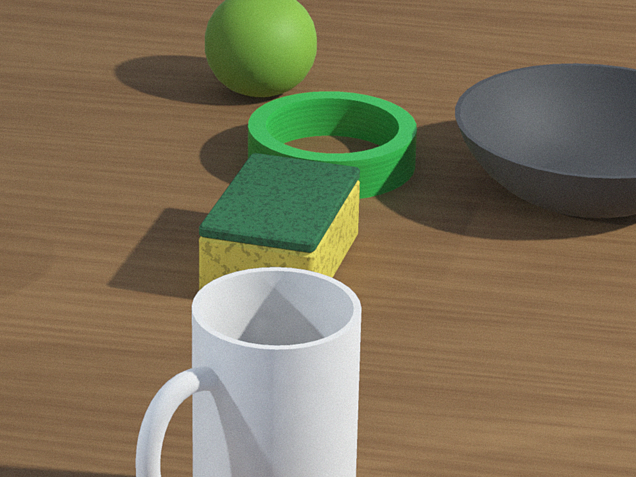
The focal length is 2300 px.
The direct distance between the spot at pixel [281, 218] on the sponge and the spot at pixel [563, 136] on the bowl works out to 24 cm.
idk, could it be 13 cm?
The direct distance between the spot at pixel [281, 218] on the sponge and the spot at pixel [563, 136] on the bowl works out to 24 cm.
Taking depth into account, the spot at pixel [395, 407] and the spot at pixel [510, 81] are 31 cm apart.
